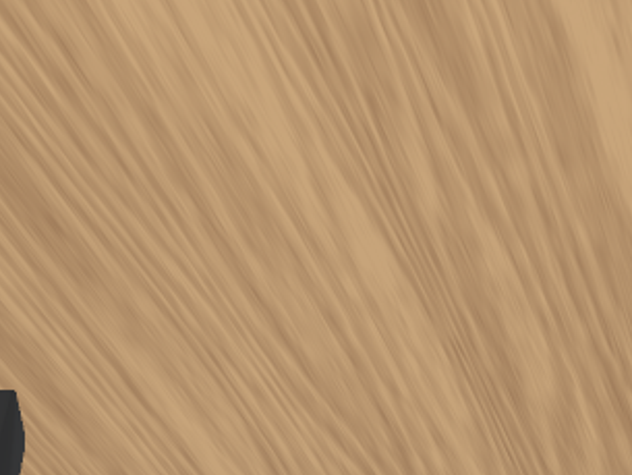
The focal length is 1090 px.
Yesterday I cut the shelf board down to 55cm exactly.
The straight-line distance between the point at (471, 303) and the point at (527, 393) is 4cm.
